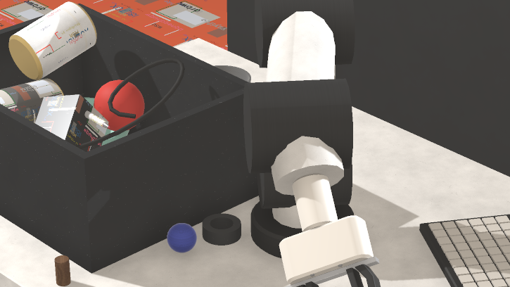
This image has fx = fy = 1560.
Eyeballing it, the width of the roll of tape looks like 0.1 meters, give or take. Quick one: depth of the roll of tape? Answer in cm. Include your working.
True span ≈ 5.1 cm
Edges: (202, 229), (240, 229)
Span in the image = 240 − 202 = 38 px
Distance from the camera = focal length × true span ÷ span in the image = 1560 × 5.1 ÷ 38 = 209.4 cm
